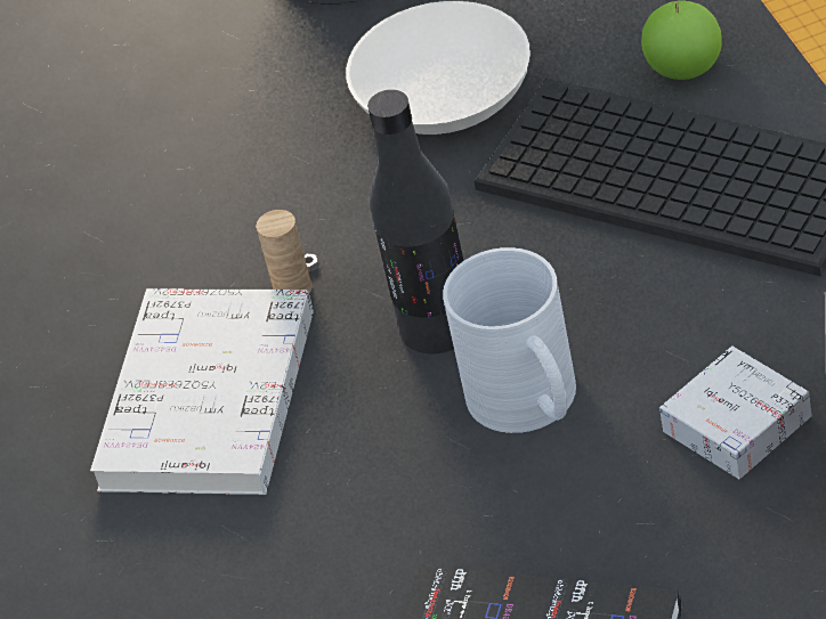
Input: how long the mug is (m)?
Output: Approx. 0.14 m
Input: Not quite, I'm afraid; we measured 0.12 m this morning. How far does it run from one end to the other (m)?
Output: 0.12 m
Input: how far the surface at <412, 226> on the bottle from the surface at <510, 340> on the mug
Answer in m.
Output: Approx. 0.1 m
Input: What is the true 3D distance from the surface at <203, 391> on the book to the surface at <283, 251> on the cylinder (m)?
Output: Approx. 0.12 m
